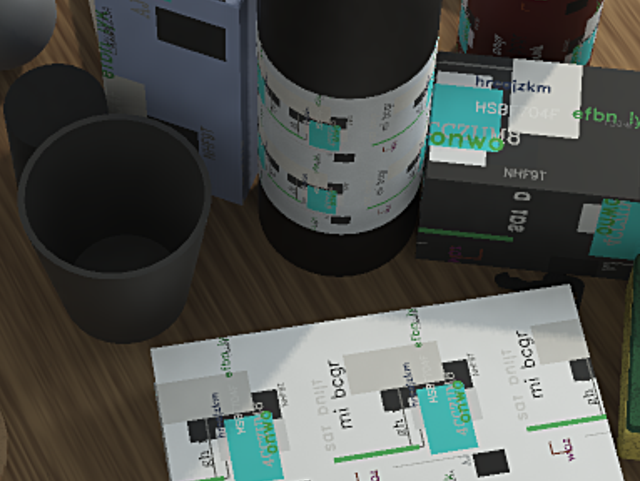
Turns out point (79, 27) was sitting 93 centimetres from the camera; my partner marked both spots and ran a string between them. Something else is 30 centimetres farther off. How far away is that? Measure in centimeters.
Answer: 123 centimetres
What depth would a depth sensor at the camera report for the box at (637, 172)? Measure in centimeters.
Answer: 82.8 centimetres
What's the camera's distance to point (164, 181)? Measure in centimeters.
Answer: 84.3 centimetres
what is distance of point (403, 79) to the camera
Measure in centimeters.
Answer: 76.3 centimetres
